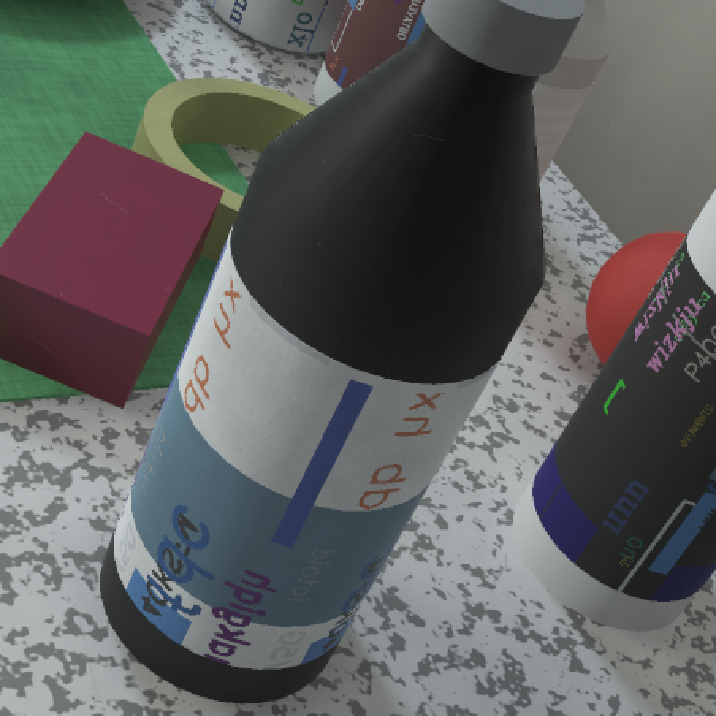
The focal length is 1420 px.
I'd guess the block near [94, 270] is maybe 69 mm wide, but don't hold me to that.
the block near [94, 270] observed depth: 436 mm
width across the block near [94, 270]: 55 mm
